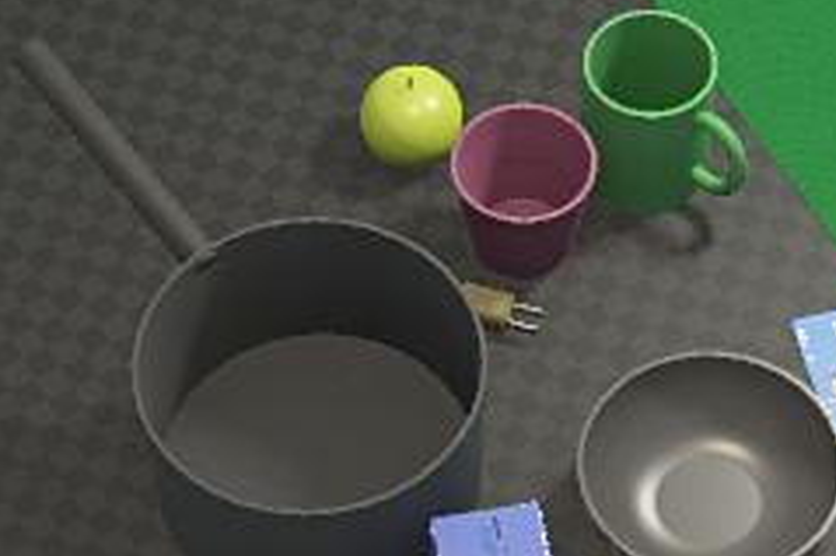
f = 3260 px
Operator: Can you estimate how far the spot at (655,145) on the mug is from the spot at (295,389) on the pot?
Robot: I'd say 0.9 feet.
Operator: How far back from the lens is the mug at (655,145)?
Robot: Close to 6.4 feet.
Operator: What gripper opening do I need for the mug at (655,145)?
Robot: The mug at (655,145): about 0.3 feet.
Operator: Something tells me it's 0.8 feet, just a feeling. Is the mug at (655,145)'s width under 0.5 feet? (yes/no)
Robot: yes
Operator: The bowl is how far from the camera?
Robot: Estimated at 6.3 feet.
